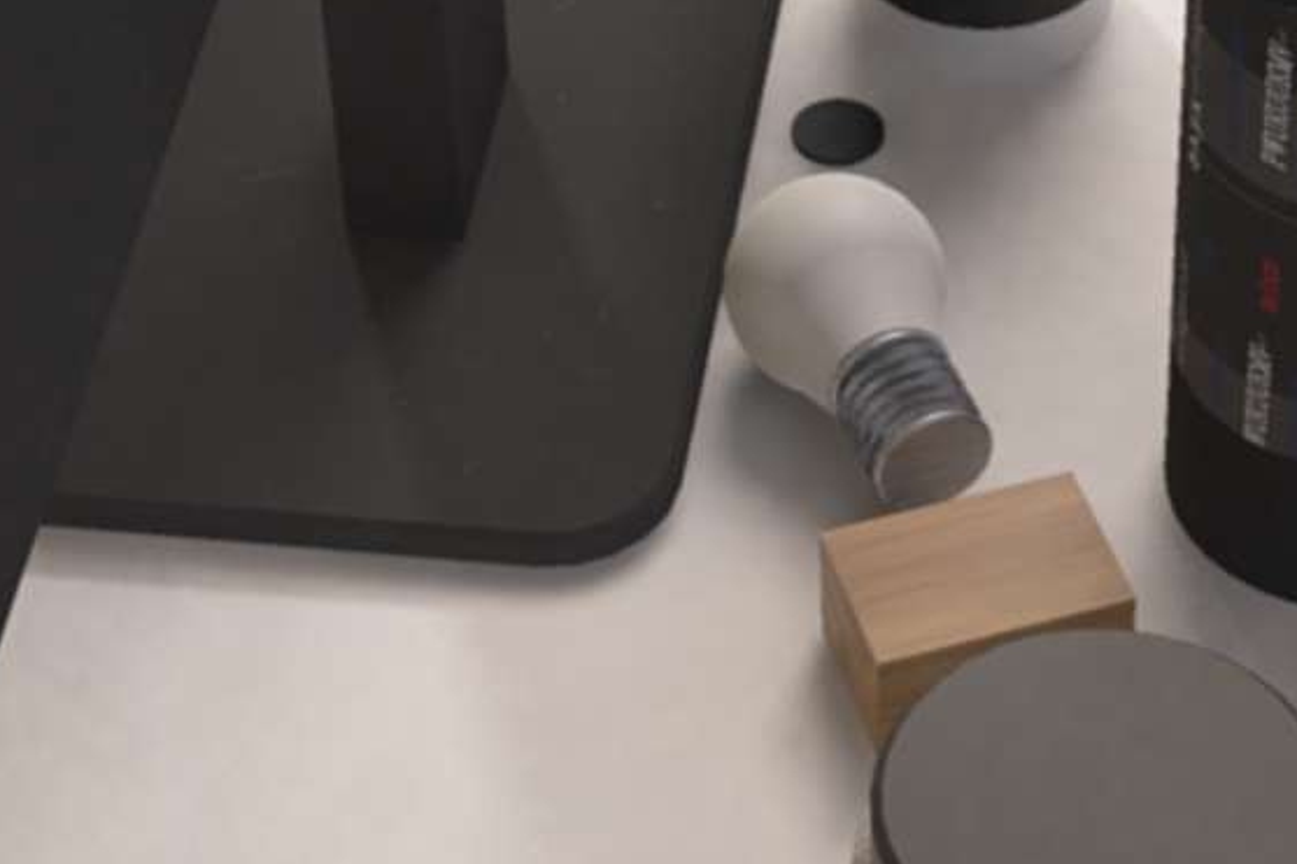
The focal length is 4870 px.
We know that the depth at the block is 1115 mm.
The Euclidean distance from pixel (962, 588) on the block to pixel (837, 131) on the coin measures 196 mm.
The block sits 1115 mm from the camera.
